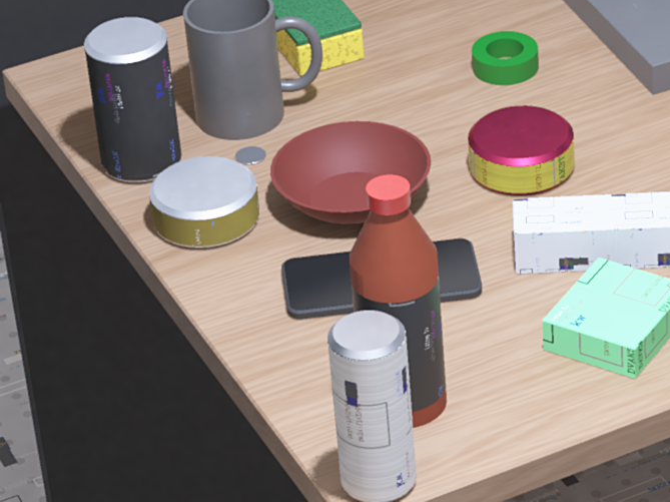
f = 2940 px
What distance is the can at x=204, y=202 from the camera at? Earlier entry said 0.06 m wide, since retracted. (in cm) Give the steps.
Real span ≈ 8.3 cm
Edge pixels: (152, 209), (257, 195)
Span in pixels = √((257 - 152)² + (209 - 195)²) = 106 px
Distance = focal length × real span / span in pixels = 2940 × 8.3 / 106 = 230.2 cm
